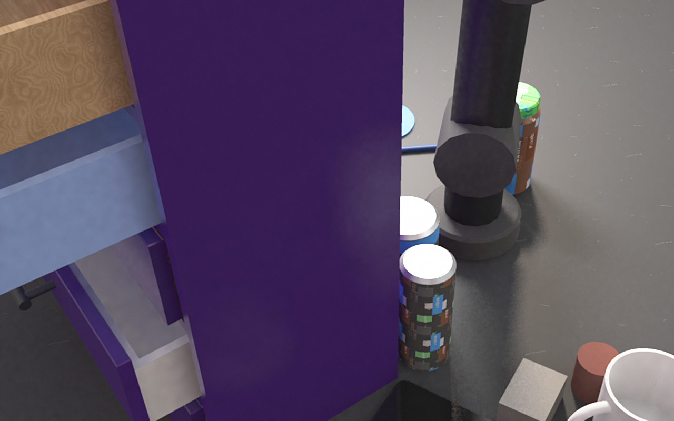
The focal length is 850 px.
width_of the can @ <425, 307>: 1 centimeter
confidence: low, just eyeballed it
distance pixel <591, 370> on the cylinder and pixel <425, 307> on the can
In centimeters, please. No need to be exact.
17 centimeters
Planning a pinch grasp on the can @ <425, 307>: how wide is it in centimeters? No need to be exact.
5 centimeters
